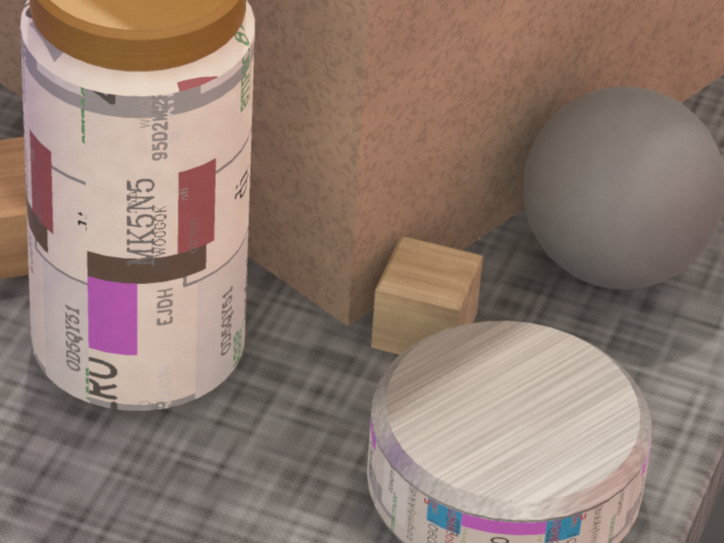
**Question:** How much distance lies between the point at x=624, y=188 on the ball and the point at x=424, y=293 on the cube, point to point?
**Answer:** About 0.072 m.

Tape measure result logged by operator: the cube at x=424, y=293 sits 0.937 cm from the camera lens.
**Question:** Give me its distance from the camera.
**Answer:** That 0.937 cm doesn't fit this picture. I'd estimate 0.937 m.

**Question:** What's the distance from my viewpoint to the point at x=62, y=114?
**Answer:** The depth is 0.851 m.

